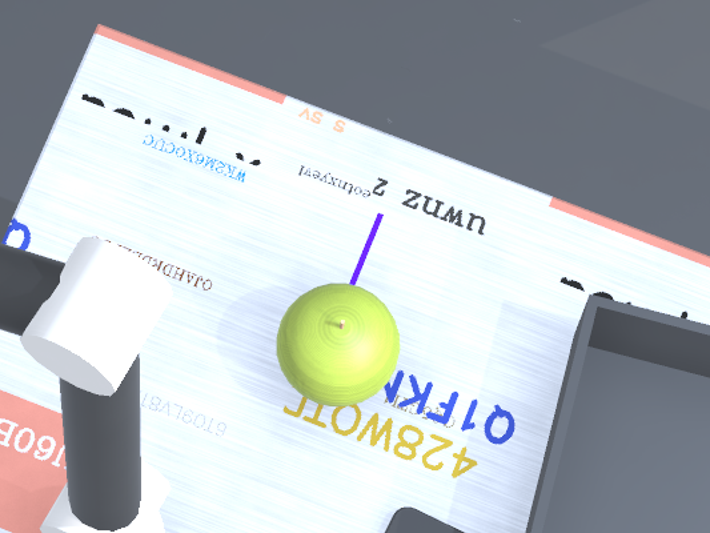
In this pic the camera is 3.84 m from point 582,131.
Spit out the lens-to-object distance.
3.84 m
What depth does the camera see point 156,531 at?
About 2.78 m
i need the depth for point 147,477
About 2.69 m
